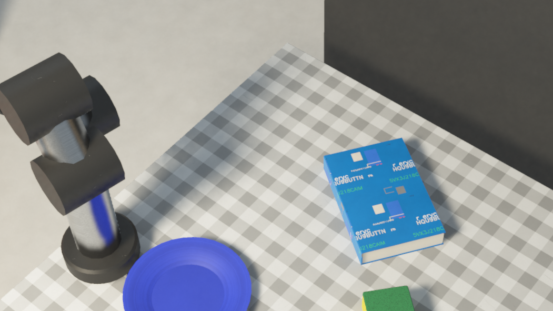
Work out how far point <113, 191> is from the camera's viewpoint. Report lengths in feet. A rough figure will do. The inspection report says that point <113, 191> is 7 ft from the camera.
7
